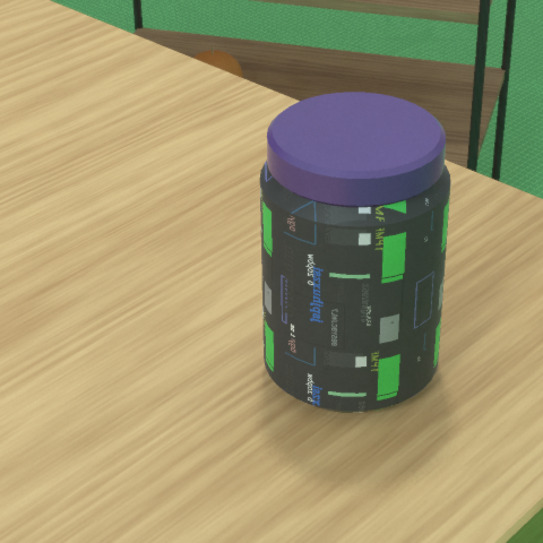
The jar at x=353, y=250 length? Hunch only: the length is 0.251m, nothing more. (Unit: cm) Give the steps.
Depth ≈ 52.3 cm
Edge pixels: (355, 92), (355, 412)
Span in pixels = 412 - 92 = 320 px
Focal length ≈ 1340 px
Actual span = depth * span in pixels / focal length = 52.3 * 320 / 1340 = 12.5 cm
